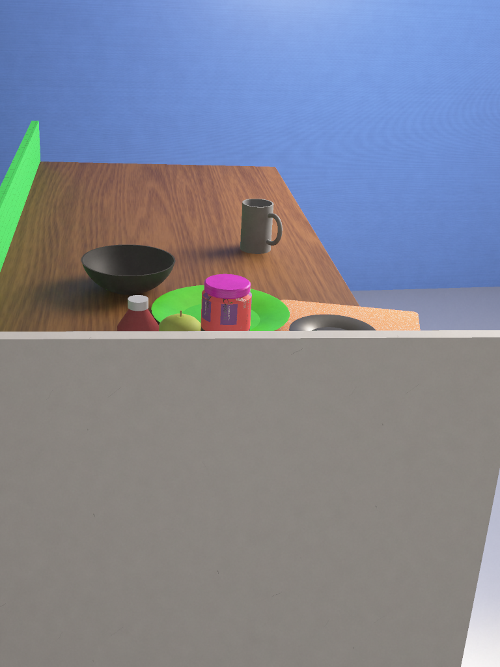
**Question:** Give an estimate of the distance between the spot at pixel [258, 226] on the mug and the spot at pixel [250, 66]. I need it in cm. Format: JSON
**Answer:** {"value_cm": 197.8}

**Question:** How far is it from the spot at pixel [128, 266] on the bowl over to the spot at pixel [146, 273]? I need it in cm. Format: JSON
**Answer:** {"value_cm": 4.2}

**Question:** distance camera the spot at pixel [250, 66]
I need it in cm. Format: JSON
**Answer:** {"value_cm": 370.7}

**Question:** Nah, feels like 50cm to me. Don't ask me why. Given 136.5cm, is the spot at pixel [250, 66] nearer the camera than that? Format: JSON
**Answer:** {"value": false}

